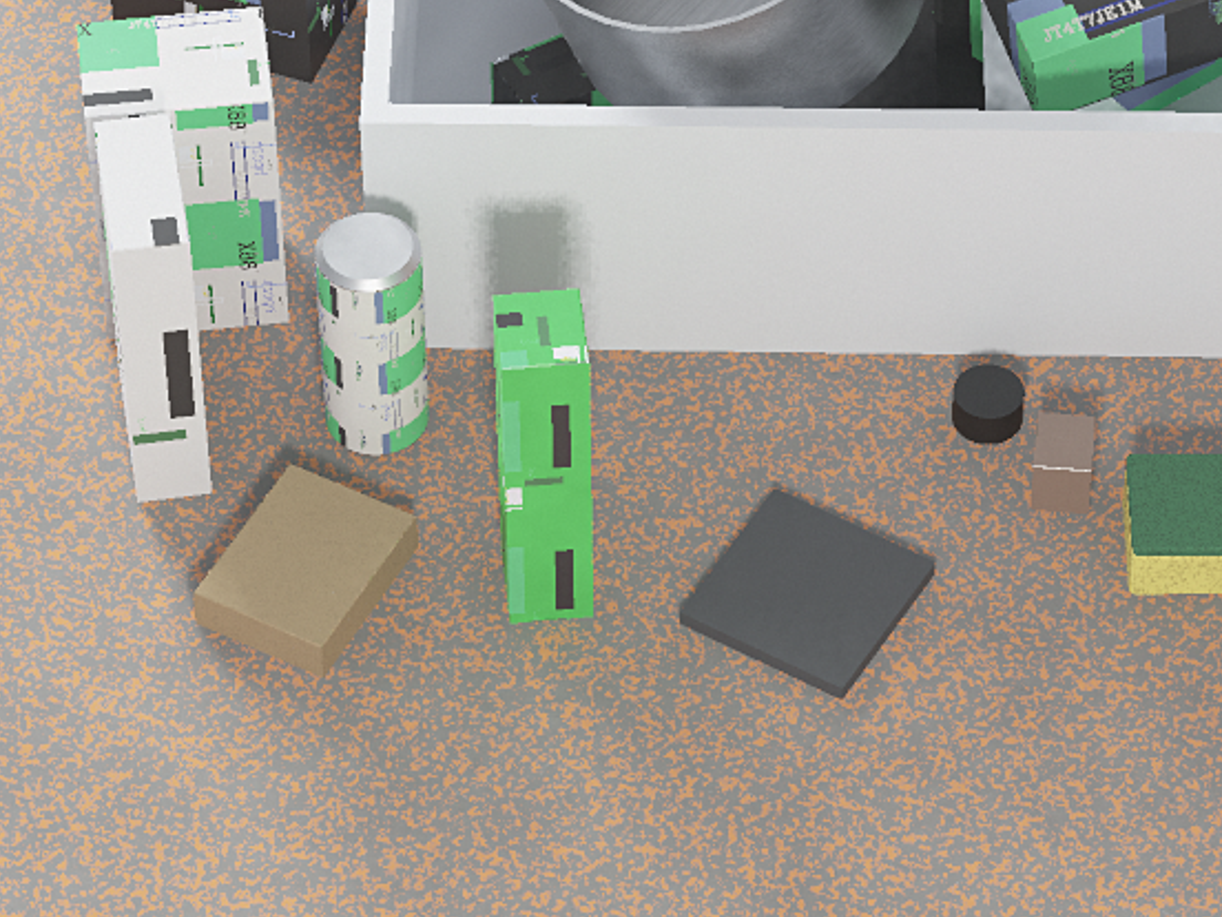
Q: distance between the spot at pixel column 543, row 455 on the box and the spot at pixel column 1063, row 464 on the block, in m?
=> 0.28m
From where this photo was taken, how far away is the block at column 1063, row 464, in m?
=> 3.1m
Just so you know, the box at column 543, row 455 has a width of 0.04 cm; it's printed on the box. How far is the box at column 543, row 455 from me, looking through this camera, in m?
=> 2.98m
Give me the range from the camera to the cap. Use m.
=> 3.15m
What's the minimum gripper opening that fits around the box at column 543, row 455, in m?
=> That 0.04 cm doesn't fit this picture. I'd estimate 0.04m.
